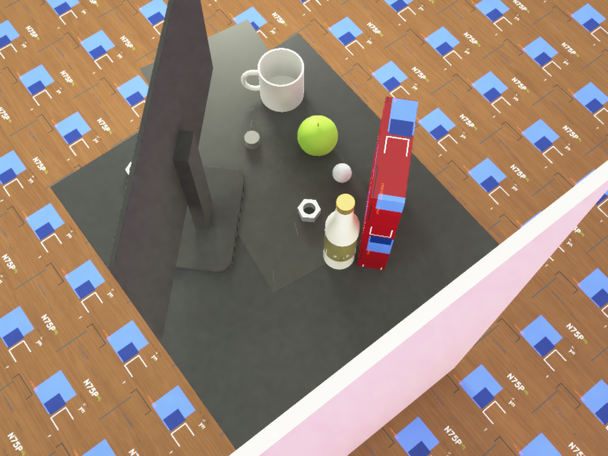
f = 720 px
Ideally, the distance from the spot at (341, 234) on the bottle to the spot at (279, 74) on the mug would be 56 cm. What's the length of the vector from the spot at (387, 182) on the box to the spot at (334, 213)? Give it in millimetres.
141mm
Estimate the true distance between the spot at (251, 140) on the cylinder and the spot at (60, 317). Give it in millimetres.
1028mm
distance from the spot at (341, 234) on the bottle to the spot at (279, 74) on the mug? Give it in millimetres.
469mm
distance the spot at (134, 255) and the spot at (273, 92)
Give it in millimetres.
582mm
